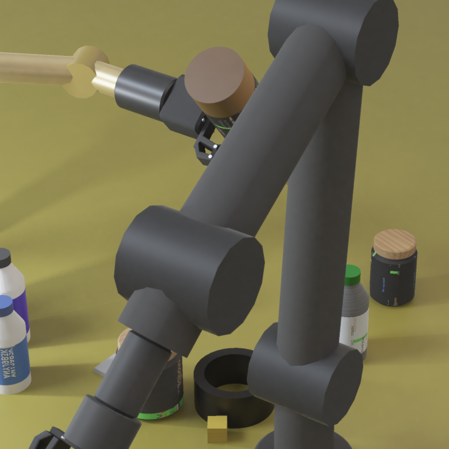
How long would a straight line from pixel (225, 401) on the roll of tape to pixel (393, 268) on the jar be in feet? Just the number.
1.1
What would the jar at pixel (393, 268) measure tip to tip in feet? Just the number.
0.4
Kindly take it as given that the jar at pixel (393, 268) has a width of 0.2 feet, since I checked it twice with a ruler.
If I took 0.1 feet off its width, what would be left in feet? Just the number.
0.1
